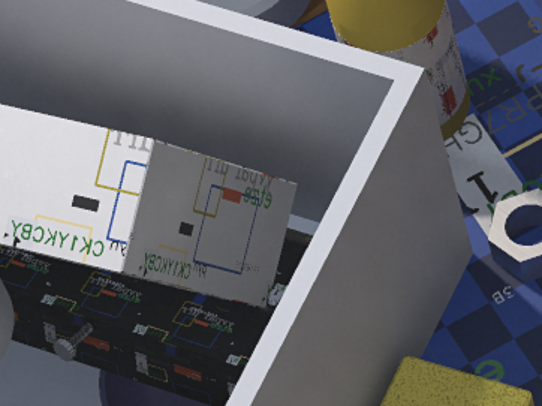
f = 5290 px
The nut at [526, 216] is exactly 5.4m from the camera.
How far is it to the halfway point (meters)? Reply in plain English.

That would be 2.7 metres.

